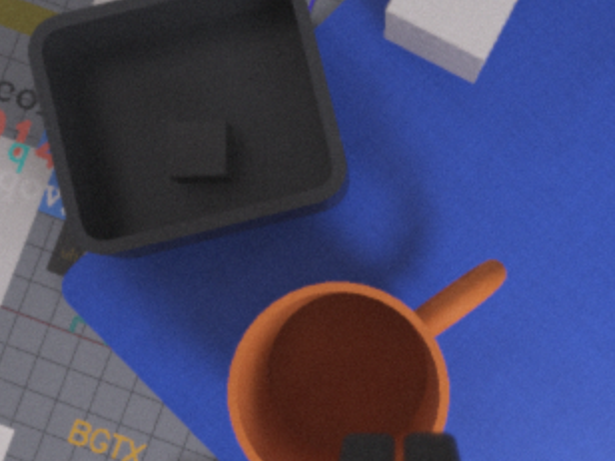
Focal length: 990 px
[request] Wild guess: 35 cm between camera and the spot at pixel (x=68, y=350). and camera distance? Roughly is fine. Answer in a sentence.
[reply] Measured from the camera, the spot at pixel (x=68, y=350) is 42 cm away.
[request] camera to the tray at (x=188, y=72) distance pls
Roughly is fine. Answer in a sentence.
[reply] In camera coordinates, the tray at (x=188, y=72) has a depth of 42 cm.
